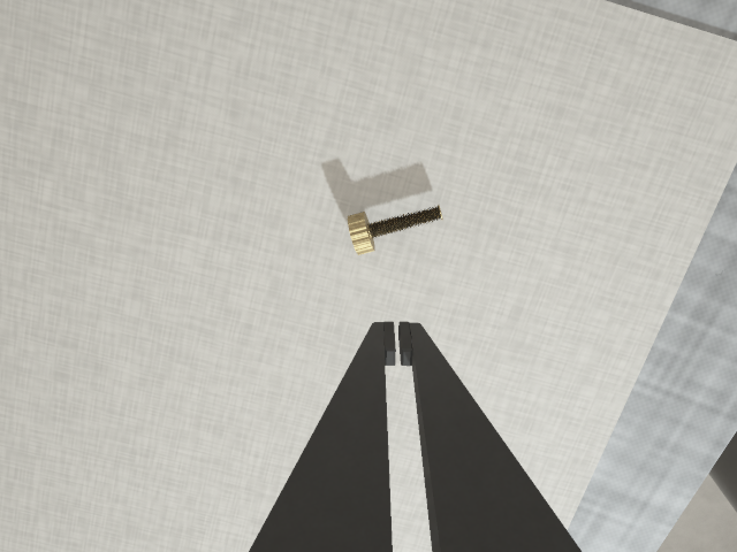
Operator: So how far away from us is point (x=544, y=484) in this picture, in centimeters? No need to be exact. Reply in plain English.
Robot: I'd estimate 27 centimeters.
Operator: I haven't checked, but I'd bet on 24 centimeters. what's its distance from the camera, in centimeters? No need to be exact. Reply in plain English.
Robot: Point (x=544, y=484) sits about 27 centimeters away.
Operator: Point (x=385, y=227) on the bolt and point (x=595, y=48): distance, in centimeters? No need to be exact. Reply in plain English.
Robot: The distance is about 9 centimeters.
